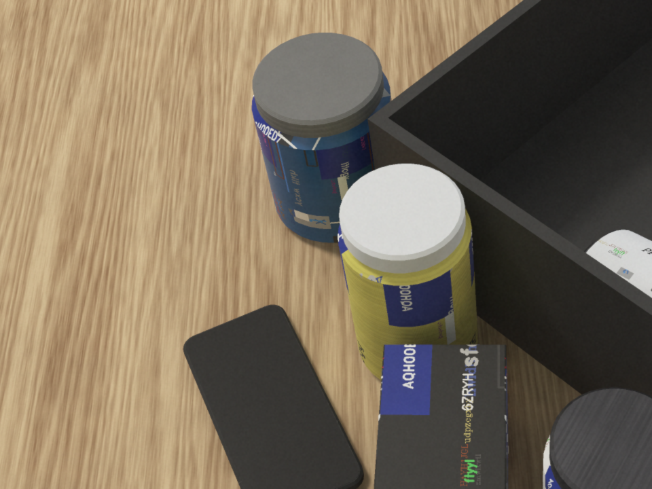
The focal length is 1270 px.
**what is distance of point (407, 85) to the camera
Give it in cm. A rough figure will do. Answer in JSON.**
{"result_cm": 92}

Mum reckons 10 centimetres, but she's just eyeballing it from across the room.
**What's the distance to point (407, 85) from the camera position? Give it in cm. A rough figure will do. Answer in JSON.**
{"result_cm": 92}

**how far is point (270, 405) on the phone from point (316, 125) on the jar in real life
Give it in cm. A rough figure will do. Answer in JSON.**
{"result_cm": 17}

